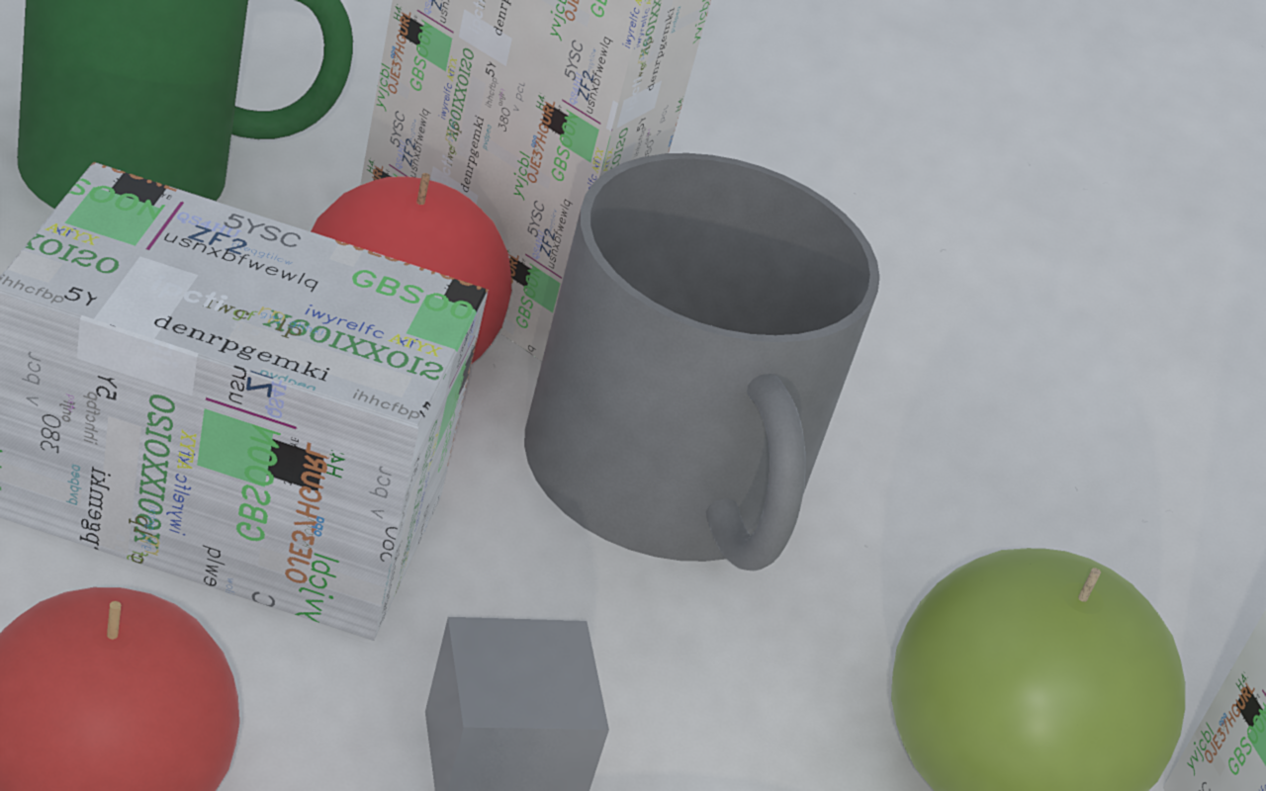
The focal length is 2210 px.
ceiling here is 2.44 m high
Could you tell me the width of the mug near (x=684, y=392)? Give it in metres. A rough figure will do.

0.09 m

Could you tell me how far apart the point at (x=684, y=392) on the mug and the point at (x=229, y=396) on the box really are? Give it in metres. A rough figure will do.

0.13 m

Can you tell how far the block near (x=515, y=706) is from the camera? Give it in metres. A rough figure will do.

0.56 m

